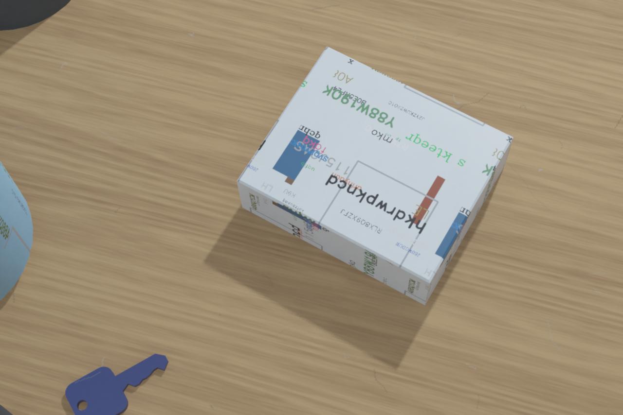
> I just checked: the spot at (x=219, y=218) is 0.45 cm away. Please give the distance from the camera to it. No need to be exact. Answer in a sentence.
0.45 cm can't be right. It looks like about 0.45m.
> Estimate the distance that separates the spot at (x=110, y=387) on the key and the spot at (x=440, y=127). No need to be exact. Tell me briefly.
Straight line: 0.16m.
